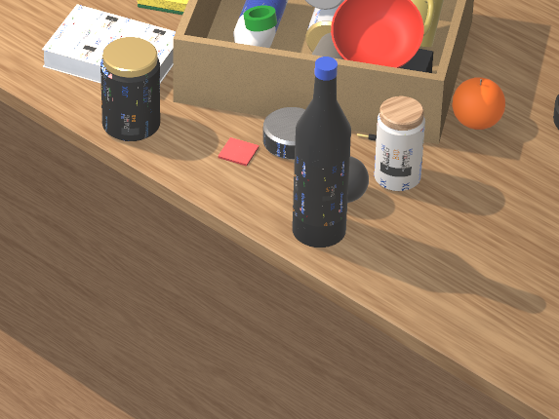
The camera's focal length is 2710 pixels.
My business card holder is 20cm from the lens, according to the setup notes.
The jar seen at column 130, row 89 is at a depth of 387cm.
